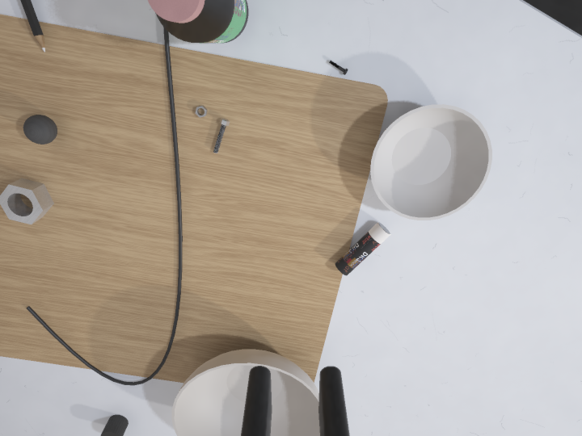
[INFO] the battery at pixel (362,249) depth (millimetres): 415
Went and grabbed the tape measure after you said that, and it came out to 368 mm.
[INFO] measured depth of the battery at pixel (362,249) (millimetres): 368
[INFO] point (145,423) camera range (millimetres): 486
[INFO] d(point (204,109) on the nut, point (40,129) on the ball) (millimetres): 132
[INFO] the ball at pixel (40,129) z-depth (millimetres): 323
